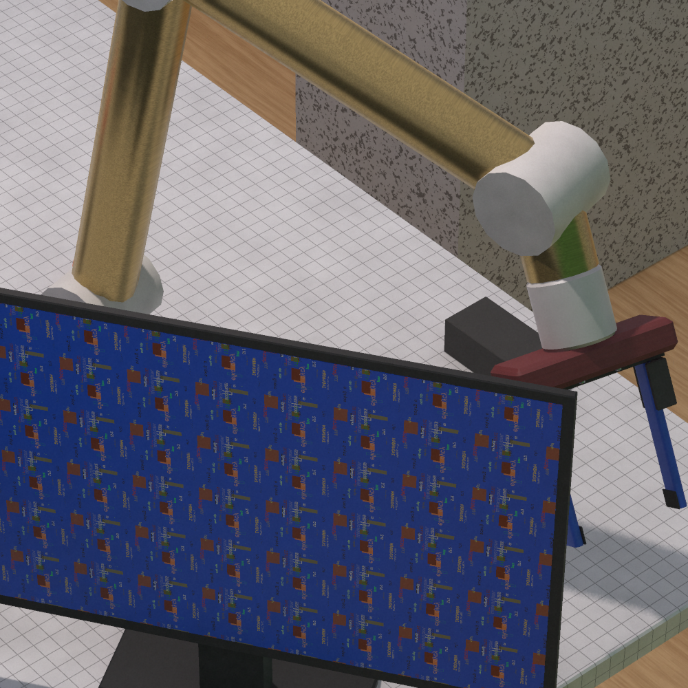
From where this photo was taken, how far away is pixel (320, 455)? 231 cm
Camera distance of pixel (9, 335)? 232 cm
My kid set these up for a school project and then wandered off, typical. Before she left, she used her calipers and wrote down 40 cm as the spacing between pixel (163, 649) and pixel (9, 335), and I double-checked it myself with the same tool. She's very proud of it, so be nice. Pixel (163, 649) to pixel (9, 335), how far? 40 cm
